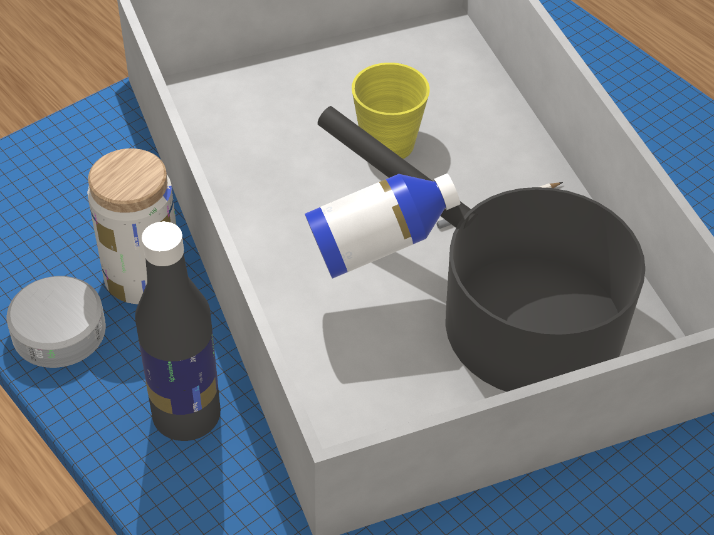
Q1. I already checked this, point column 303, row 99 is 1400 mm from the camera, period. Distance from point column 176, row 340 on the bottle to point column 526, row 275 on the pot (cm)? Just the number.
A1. 36.9

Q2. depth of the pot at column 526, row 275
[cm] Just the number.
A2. 124.4

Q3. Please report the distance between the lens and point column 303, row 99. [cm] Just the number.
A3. 140

